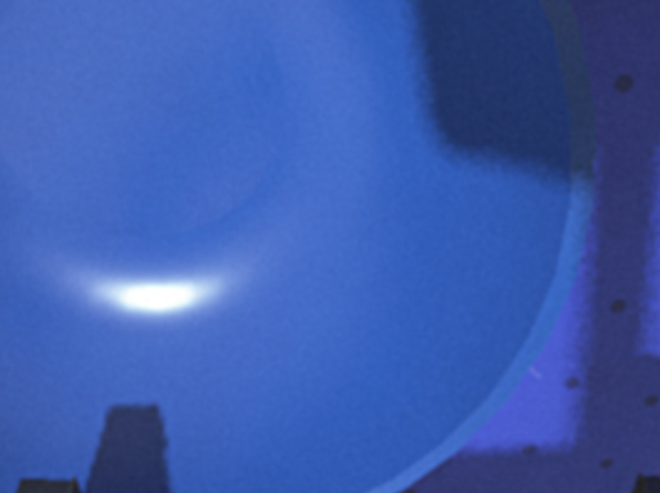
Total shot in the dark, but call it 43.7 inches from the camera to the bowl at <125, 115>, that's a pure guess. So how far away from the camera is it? 5.3 inches.
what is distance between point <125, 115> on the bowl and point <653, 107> 3.7 inches.
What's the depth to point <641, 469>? 7.4 inches.
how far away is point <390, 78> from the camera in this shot 4.8 inches.
